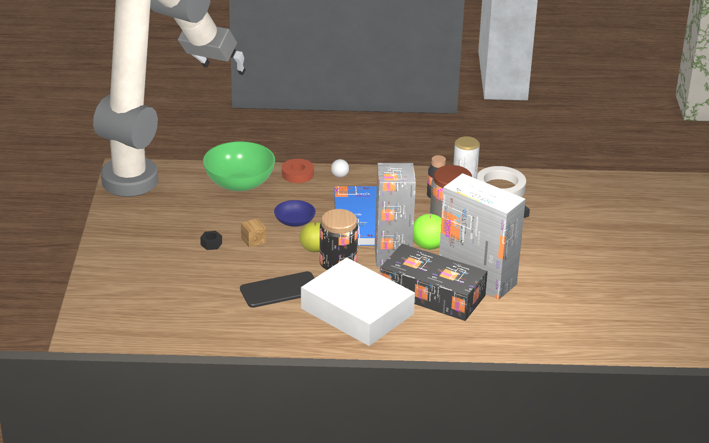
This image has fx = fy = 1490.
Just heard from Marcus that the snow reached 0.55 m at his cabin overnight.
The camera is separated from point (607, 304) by 2.92 m.
